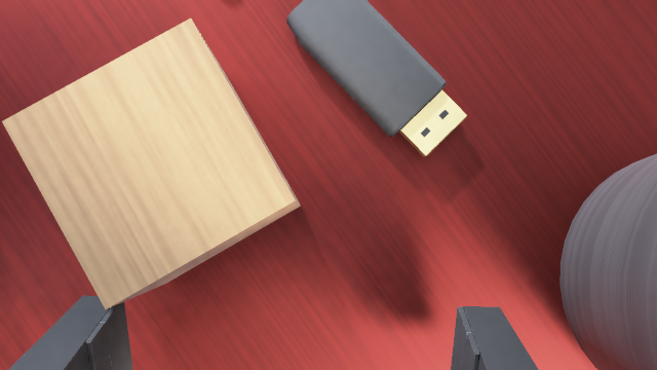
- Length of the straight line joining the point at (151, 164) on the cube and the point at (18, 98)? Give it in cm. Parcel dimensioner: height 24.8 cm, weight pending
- They're about 6.2 cm apart.
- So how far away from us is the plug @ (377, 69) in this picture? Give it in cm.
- 12.6 cm.
